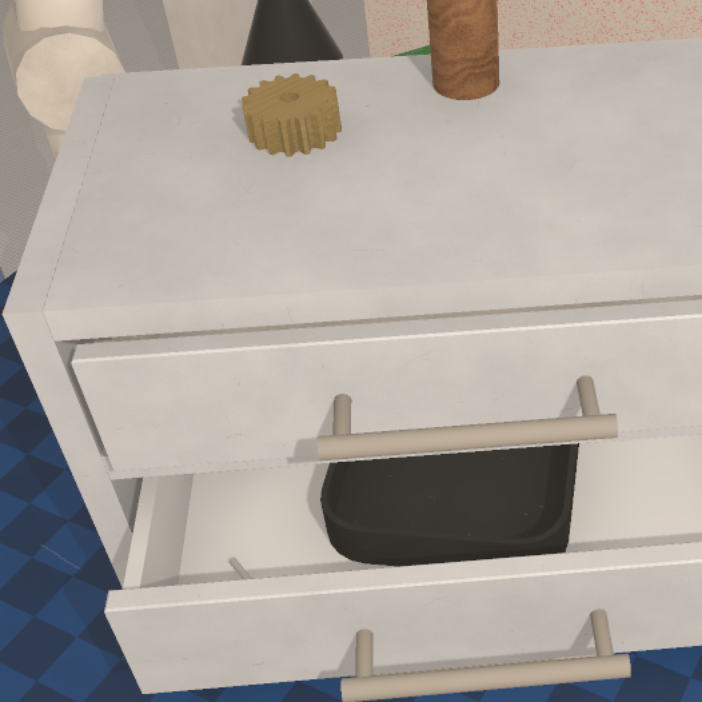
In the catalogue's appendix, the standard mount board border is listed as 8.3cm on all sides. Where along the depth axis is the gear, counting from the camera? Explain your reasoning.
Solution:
Physical size ~ 4.6 cm
Edge pixels: (245, 121), (338, 108)
Size in the image = sqrt((338 - 245)**2 + (121 - 108)**2) = 94 px
Focal length ~ 1130 px
Distance = focal length * physical size / size in the image = 1130 * 4.6 / 94 = 55.3 cm
